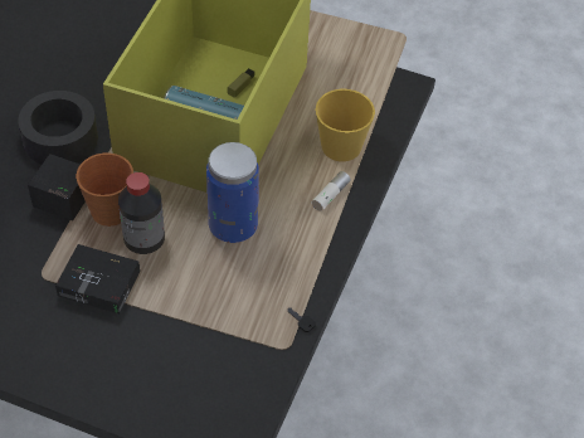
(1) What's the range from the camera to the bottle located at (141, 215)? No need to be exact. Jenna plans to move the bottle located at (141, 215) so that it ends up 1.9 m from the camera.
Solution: about 1.5 m
